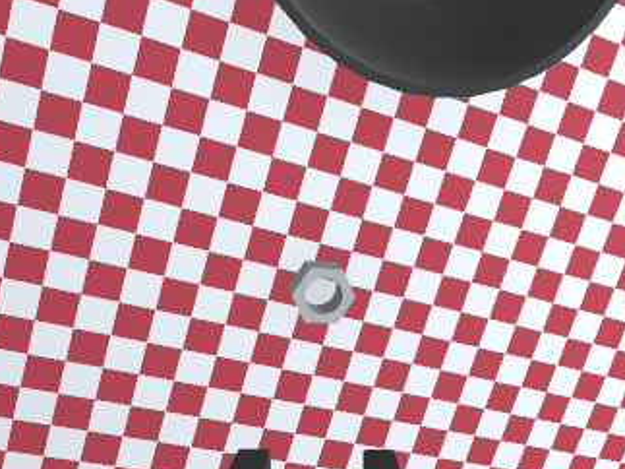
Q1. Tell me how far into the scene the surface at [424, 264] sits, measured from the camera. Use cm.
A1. ~25 centimetres.

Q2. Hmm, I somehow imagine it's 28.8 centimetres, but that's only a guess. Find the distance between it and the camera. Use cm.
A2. ~25 centimetres.

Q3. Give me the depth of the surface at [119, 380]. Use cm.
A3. ~23.9 centimetres.

